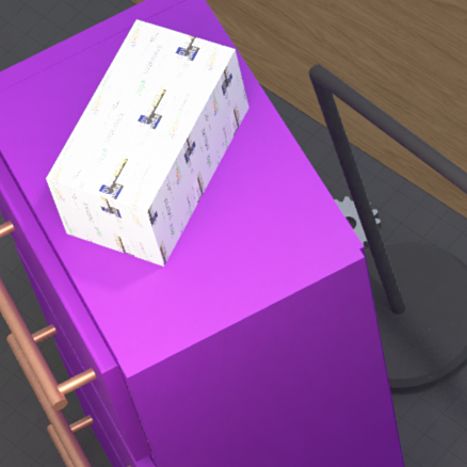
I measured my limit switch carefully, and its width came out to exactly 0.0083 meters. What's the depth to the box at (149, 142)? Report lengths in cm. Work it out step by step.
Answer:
Physical span ≈ 9.5 cm
Edge pixels: (86, 107), (212, 174)
Apparent span = √((212 - 86)² + (174 - 107)²) = 143 px
Focal length ≈ 2540 px
Distance from the camera = focal length × physical span / apparent span = 2540 × 9.5 / 143 = 168.7 cm
